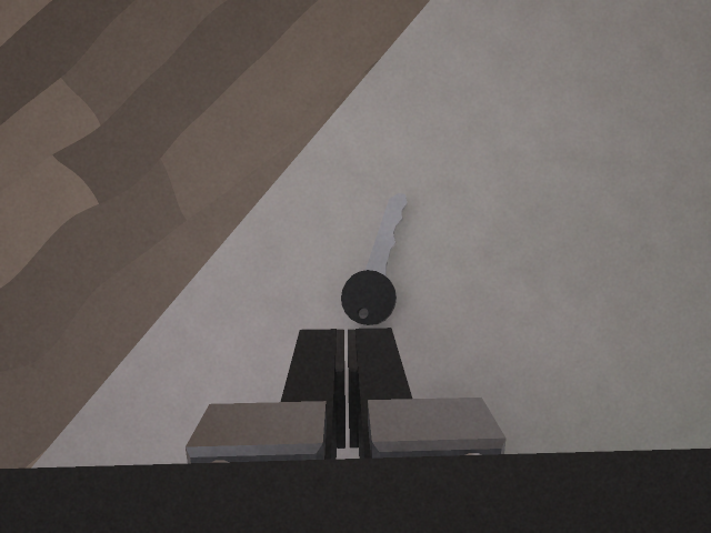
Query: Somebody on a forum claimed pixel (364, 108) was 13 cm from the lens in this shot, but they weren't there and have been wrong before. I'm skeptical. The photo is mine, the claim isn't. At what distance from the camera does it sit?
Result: Relative to the camera, pixel (364, 108) sits at a depth of 15.3 cm.
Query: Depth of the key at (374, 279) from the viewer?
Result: Measured from the camera, the key at (374, 279) is 13.6 cm away.
